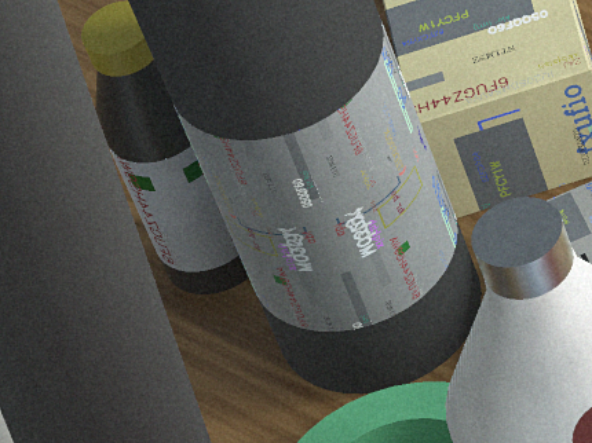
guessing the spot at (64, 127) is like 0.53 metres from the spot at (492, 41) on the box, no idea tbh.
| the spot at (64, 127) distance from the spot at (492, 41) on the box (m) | 0.65 |
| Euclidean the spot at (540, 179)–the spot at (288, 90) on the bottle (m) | 0.2 |
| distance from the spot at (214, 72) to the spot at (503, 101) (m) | 0.18 |
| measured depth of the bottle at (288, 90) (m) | 1.68 |
